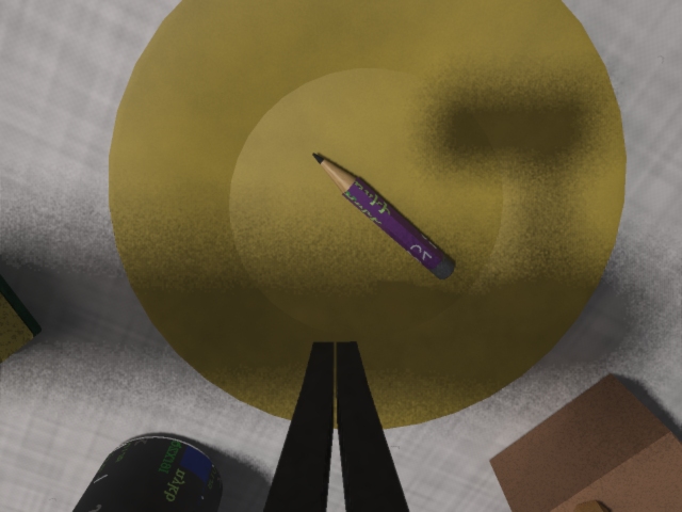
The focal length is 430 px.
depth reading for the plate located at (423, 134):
19.8 cm
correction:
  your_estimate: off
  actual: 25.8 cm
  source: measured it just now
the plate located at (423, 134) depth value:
25.8 cm
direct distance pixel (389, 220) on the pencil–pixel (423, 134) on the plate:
5.5 cm
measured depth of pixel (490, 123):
25.5 cm
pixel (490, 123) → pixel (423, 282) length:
10.8 cm
